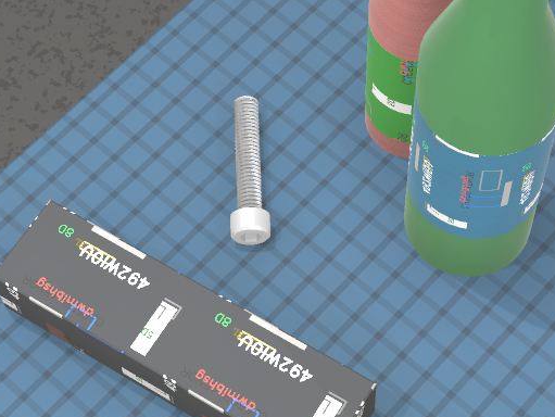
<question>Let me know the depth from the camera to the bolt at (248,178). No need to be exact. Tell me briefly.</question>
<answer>Depth: 74 cm.</answer>
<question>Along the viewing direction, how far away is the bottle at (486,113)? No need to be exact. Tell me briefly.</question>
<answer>60 cm from the camera.</answer>
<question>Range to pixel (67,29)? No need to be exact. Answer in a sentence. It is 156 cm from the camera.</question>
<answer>You said it's 156 cm.</answer>
